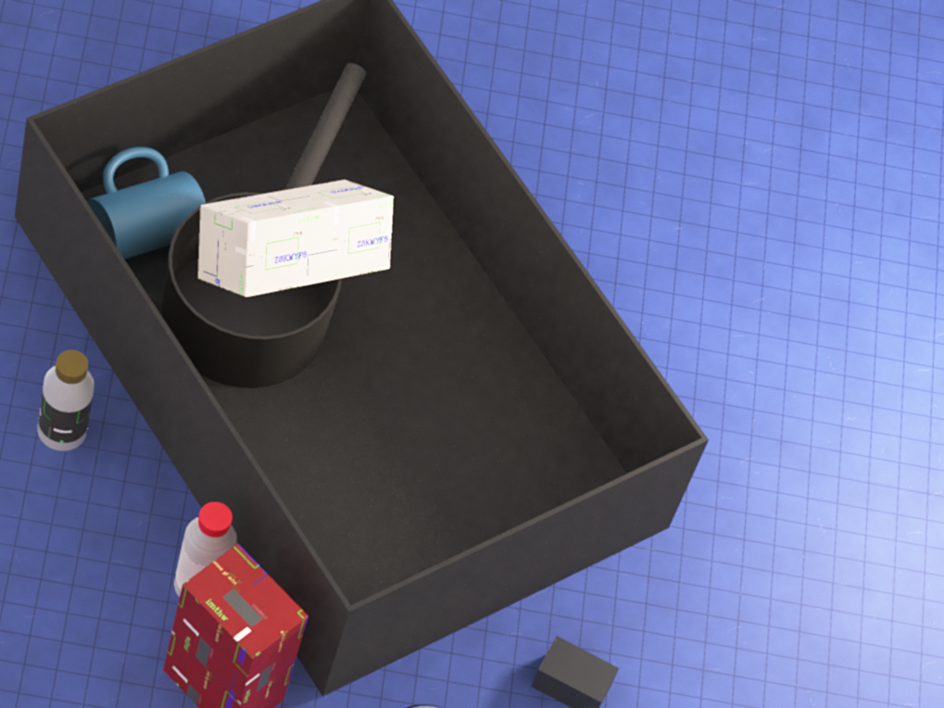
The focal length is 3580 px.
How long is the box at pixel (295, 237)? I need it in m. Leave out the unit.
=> 0.2
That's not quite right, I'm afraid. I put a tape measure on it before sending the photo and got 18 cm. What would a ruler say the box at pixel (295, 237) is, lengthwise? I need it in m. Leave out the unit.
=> 0.18
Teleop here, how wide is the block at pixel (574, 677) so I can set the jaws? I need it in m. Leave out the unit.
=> 0.06
